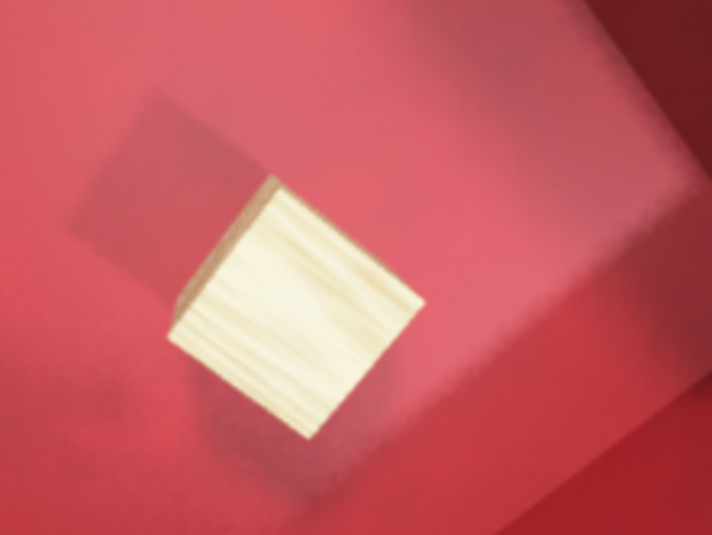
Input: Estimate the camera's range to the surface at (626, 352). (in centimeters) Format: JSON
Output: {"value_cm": 22}
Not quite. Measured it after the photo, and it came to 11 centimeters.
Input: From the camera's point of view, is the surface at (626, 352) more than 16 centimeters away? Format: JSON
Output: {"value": false}
